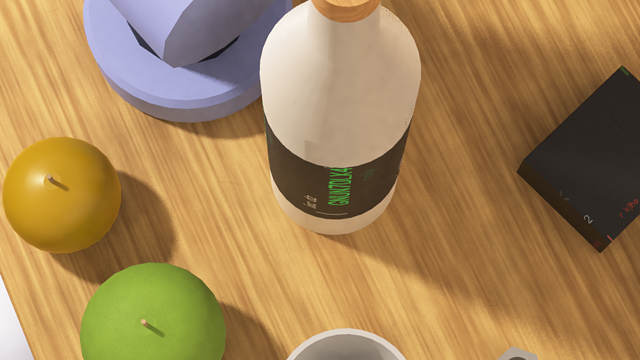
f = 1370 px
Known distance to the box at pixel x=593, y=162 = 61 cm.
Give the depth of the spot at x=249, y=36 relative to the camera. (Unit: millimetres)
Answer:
620 mm.
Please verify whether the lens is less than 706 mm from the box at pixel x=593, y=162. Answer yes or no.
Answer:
Yes.
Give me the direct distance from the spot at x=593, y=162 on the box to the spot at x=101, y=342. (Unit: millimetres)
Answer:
229 mm.
